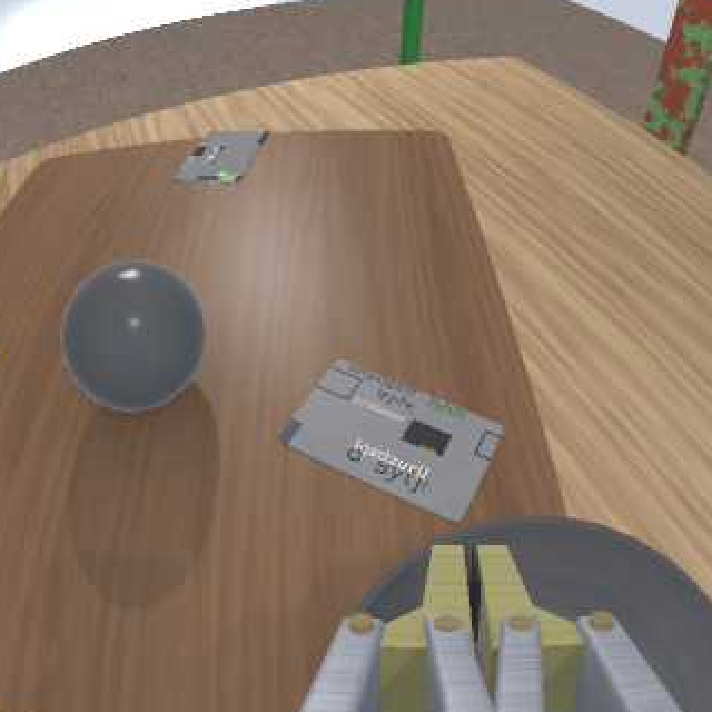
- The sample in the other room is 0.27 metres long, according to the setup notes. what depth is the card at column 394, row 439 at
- Estimated at 0.243 metres.
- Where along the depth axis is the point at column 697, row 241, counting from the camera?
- 0.357 metres.
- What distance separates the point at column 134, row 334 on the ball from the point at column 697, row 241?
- About 0.37 metres apart.
